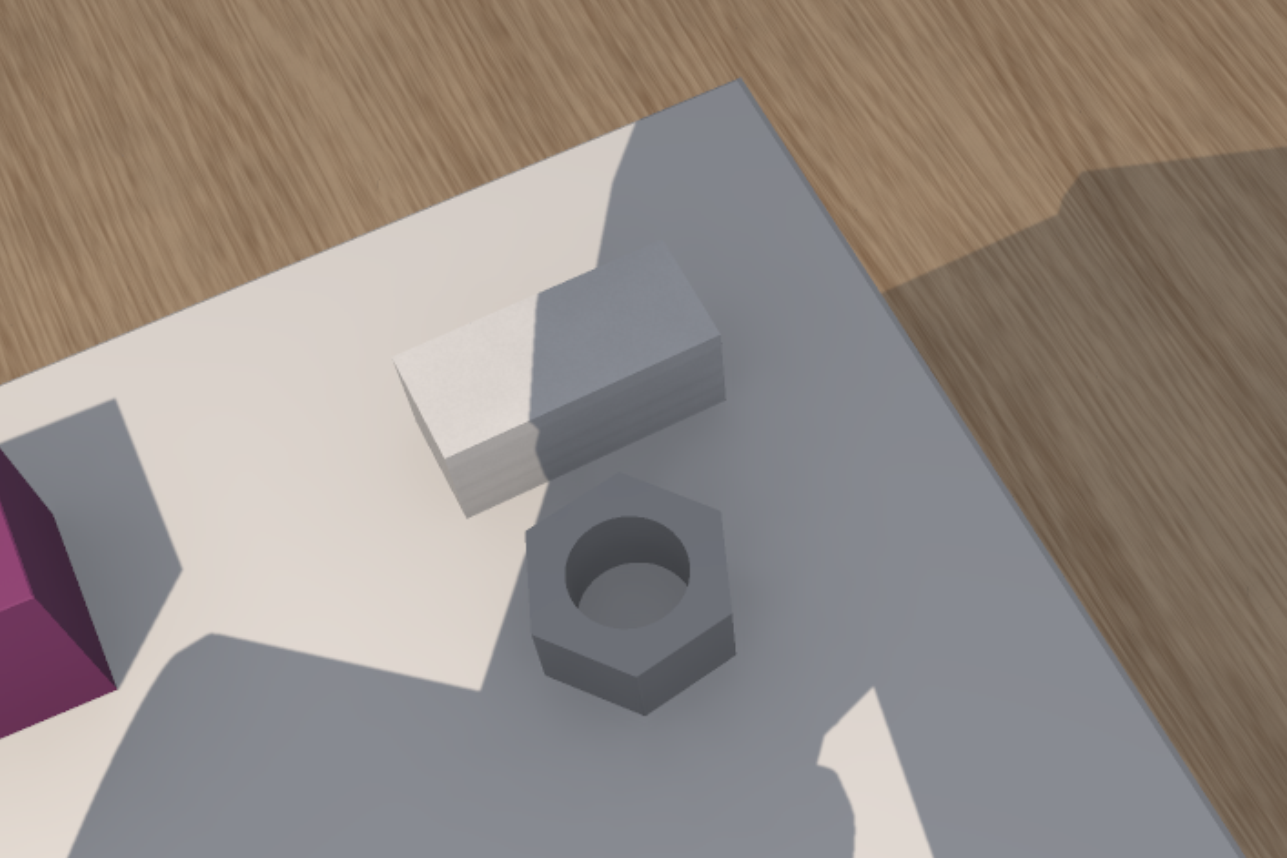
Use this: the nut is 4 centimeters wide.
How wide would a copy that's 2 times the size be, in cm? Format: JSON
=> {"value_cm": 8}
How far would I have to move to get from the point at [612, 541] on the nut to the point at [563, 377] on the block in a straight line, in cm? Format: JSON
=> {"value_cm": 4}
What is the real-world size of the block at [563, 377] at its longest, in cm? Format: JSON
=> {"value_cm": 6}
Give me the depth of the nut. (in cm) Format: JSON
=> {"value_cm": 39}
